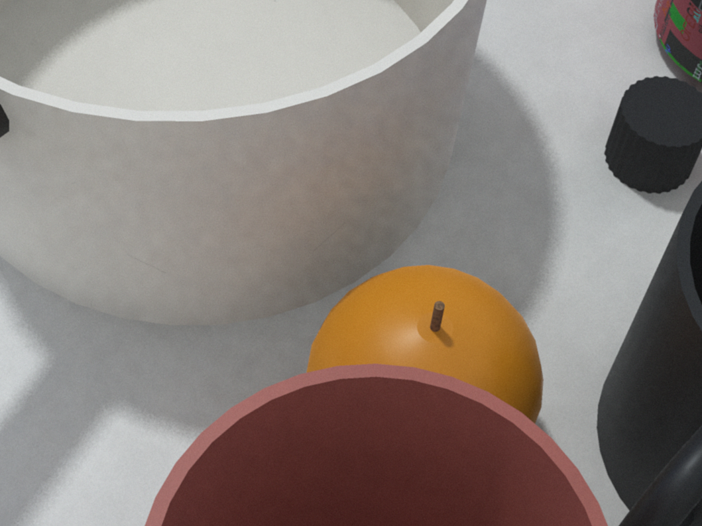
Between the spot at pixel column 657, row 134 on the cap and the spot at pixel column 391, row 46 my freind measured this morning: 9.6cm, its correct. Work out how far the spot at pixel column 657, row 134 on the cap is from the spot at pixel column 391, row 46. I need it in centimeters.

9.6

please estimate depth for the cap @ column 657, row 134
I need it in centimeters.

38

